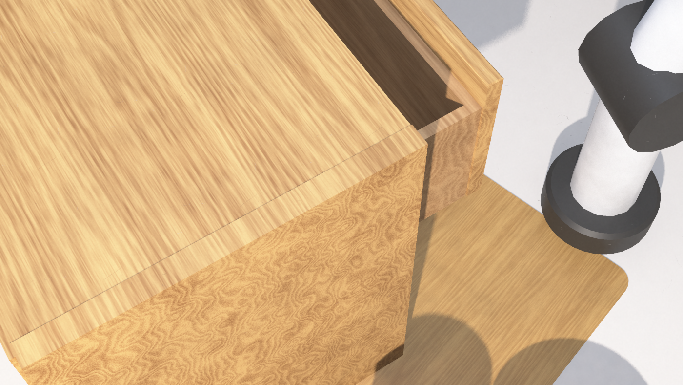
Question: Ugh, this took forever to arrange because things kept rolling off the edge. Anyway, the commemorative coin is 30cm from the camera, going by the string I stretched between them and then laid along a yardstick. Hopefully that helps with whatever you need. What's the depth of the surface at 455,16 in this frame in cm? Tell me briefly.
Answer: That's 103.5 centimetres.

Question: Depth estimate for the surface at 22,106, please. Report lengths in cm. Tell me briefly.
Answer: Roughly 58.6 centimetres from the viewpoint.

